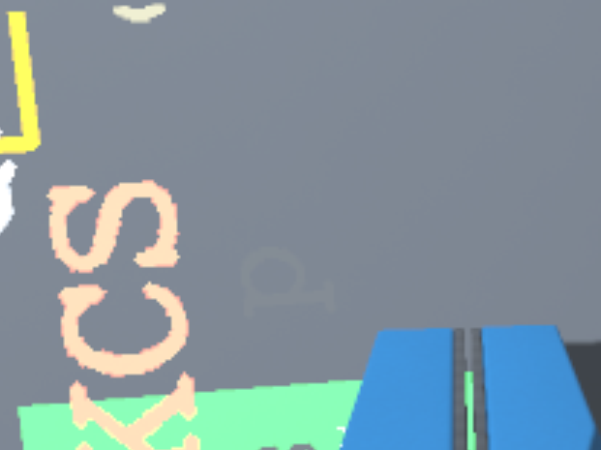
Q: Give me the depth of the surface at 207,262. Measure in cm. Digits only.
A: 14.7
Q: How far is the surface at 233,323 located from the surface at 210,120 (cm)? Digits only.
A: 3.4
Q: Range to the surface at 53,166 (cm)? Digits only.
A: 14.7
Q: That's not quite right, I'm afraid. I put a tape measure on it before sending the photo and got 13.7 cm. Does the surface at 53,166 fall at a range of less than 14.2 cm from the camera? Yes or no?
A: Yes.
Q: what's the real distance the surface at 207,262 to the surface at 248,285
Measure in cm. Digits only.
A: 0.7
